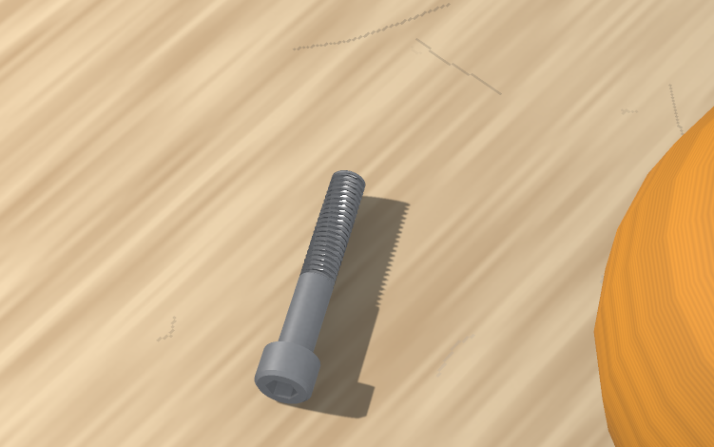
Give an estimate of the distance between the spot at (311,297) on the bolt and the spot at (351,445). ~2.4 centimetres
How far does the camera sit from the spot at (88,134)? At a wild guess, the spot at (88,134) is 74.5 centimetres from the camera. ~34.3 centimetres
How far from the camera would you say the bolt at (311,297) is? ~31.8 centimetres
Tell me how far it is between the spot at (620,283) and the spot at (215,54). ~10.7 centimetres
